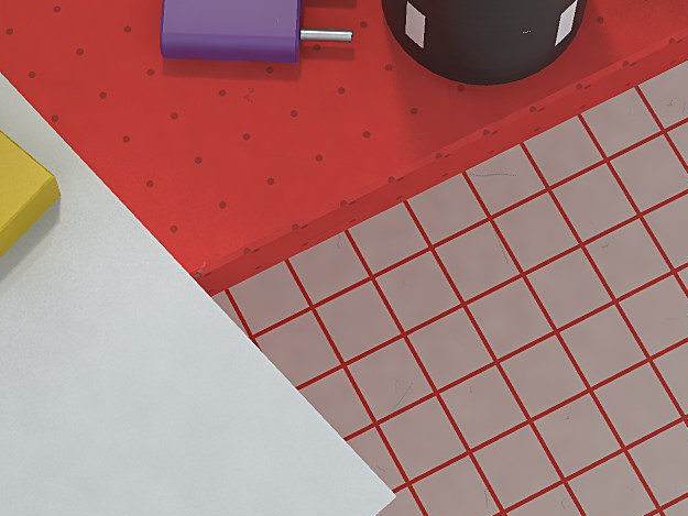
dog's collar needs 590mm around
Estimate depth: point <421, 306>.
1520mm

